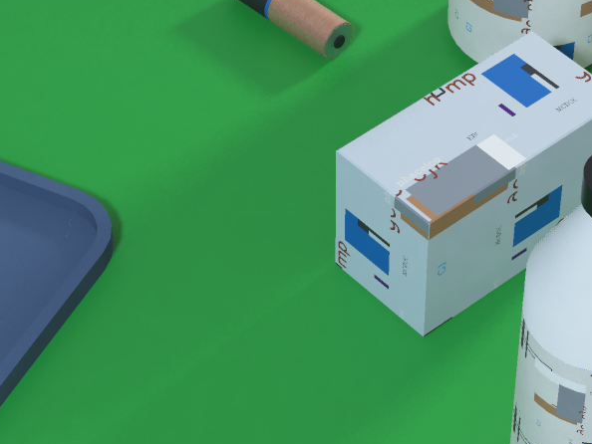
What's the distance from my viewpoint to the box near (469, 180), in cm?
102.7 centimetres
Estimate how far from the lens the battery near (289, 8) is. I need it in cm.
118.9 centimetres
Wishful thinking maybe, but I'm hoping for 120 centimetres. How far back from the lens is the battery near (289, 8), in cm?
118.9 centimetres
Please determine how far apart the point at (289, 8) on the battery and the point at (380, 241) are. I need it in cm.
18.4 centimetres
